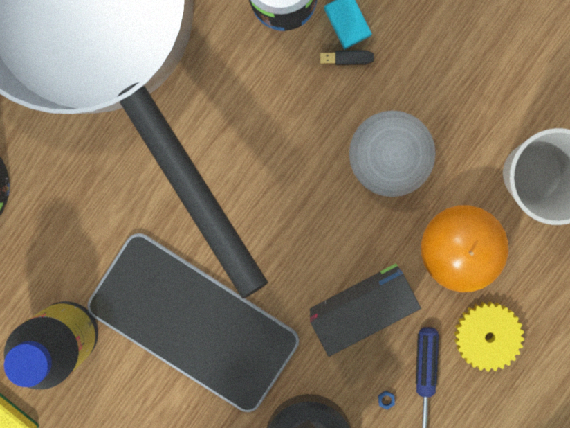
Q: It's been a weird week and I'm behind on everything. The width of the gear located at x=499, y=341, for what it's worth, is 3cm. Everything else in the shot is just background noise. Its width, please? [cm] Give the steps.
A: True size = 3.0 cm (given)
There's nothing to calculate: the width is 3.0 cm.
